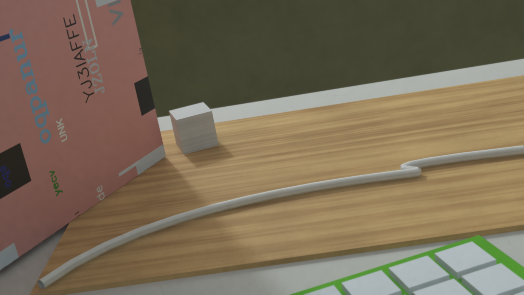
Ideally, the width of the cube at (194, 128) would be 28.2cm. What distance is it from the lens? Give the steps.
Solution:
Real span ~ 2.6 cm
Edges: (173, 133), (214, 123)
Span in pixels = sqrt((214 - 173)**2 + (133 - 123)**2) = 42 px
Focal length ~ 750 px
Distance = focal length * real span / span in pixels = 750 * 2.6 / 42 = 46.4 cm
